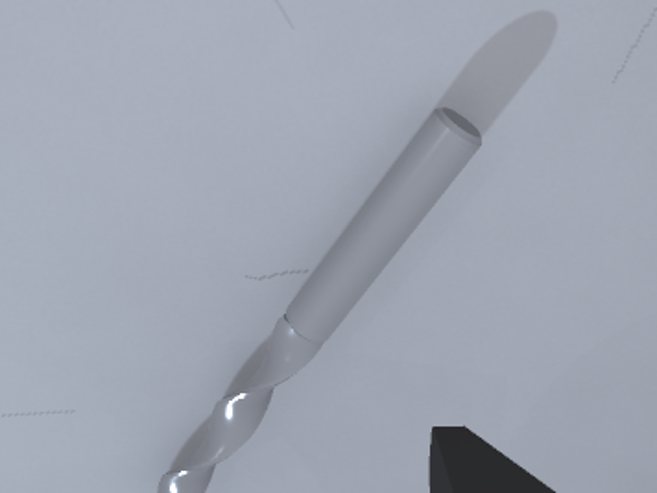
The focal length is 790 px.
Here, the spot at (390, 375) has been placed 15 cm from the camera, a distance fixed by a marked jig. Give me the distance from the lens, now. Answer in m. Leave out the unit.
0.15
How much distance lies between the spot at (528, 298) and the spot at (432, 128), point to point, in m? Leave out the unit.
0.042
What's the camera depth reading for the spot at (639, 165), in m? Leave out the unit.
0.128
